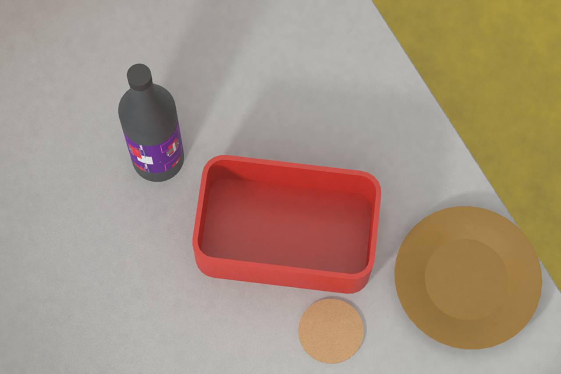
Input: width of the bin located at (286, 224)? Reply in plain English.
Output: I'd say 17 cm.
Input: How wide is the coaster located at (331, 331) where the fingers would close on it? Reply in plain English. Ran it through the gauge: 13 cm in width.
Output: 13 cm wide.
